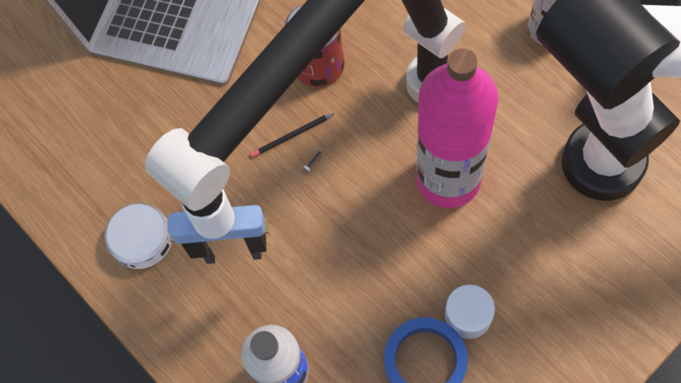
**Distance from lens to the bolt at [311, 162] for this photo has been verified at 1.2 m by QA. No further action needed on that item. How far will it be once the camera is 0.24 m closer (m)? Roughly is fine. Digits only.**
0.96

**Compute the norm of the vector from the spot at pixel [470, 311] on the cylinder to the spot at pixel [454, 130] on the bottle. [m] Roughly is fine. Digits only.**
0.25

